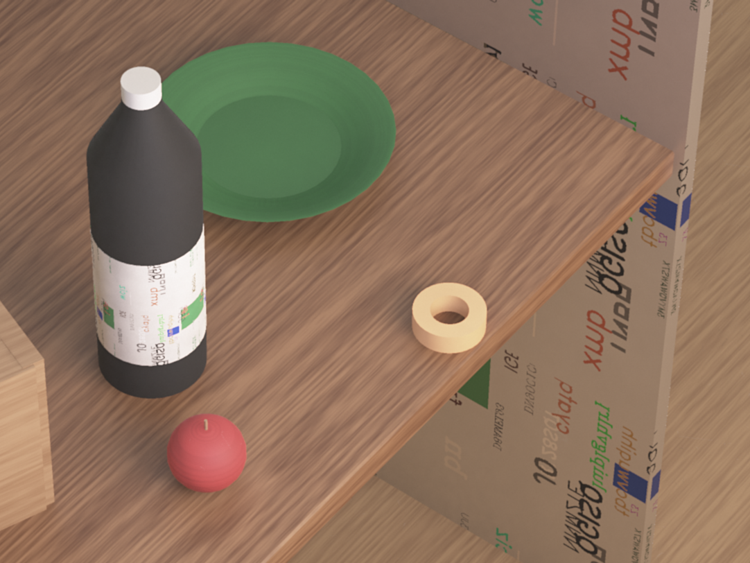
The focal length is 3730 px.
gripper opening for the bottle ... 0.09 meters
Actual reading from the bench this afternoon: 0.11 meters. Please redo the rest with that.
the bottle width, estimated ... 0.11 meters
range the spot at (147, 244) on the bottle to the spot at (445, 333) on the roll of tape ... 0.36 meters
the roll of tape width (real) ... 0.08 meters
